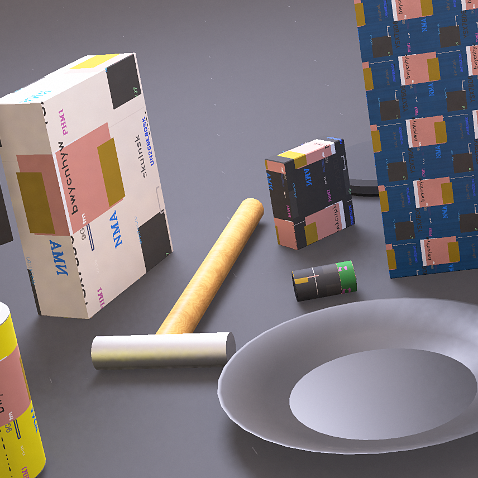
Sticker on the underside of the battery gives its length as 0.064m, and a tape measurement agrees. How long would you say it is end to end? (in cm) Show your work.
True span = 6.4 cm (as stated)
There's nothing to calculate: the length is 6.4 cm.
